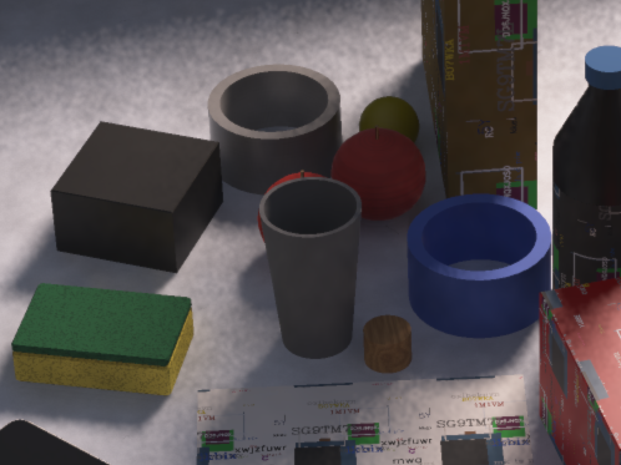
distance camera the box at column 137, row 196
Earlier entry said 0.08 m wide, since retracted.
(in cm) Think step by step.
Physical size ≈ 11.3 cm
Opposite edges: (57, 182), (216, 210)
Size in the image = √((216 - 57)² + (210 - 182)²) = 161 px
Focal length ≈ 3210 px
Depth = focal length × physical size / size in the image = 3210 × 11.3 / 161 = 225.3 cm
